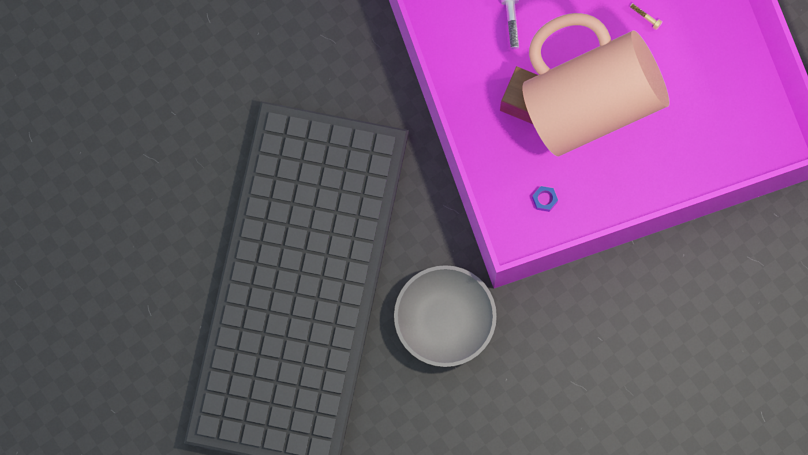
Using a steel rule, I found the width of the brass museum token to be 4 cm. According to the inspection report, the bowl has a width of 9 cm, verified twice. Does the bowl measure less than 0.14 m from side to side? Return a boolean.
true
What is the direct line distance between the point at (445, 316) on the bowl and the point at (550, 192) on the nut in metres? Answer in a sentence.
I get 0.15 m.
